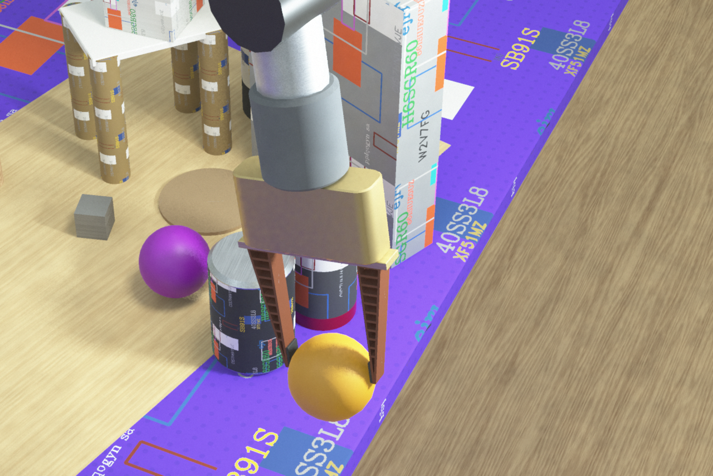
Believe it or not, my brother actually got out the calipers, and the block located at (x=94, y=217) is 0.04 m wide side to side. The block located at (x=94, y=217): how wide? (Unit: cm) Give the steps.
Actual span ~ 4.0 cm, as given
There's nothing to calculate: the width is 4.0 cm.
